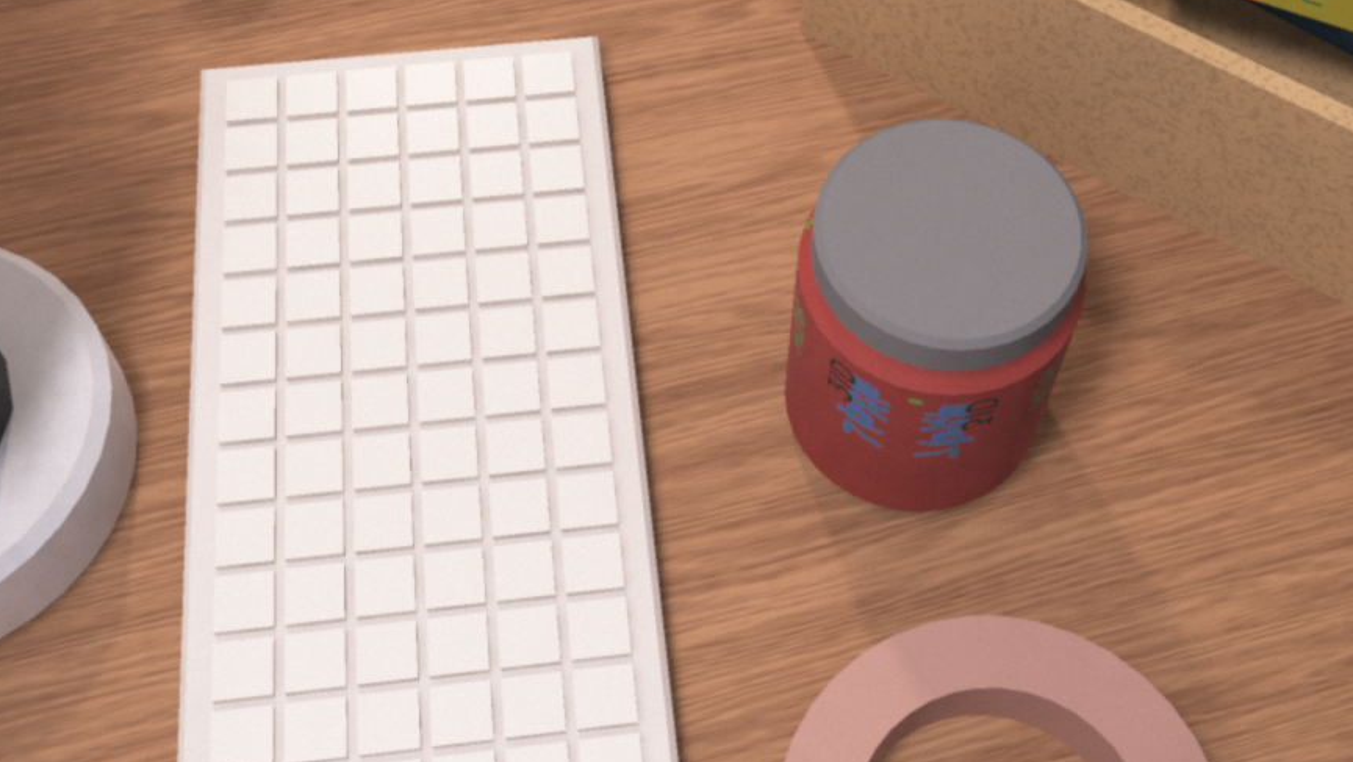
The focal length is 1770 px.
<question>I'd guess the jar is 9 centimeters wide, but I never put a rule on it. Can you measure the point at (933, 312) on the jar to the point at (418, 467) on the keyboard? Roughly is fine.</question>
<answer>16 centimeters.</answer>
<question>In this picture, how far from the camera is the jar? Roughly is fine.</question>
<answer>44 centimeters.</answer>
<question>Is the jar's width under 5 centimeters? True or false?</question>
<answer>False.</answer>
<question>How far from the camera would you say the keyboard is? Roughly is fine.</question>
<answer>51 centimeters.</answer>
